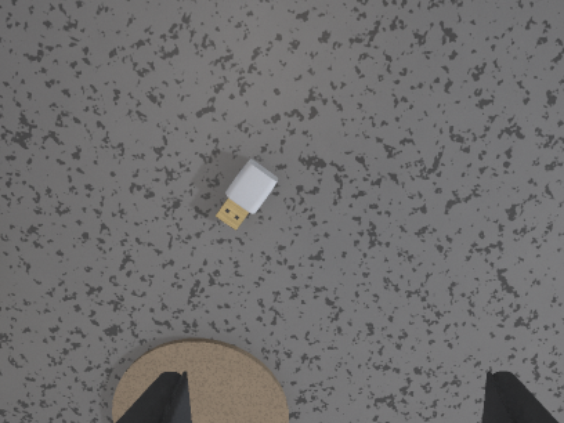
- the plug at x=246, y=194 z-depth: 25.4 cm
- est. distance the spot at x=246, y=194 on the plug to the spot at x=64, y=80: 9.5 cm
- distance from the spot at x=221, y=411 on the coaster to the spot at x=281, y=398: 3.3 cm
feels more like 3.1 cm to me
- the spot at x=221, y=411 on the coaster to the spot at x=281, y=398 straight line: 3.3 cm
